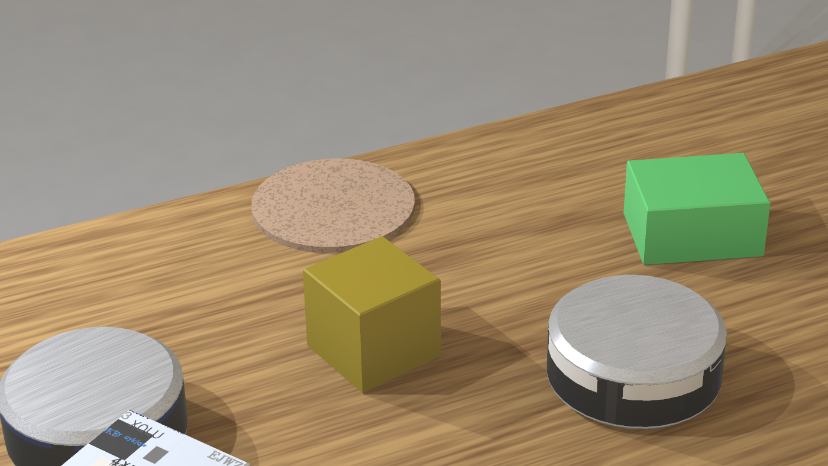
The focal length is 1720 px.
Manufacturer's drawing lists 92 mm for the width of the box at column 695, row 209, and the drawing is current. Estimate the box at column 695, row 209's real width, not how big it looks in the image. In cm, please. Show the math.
Physical size = 9.2 cm (as stated)
So the width is 9.2 cm.
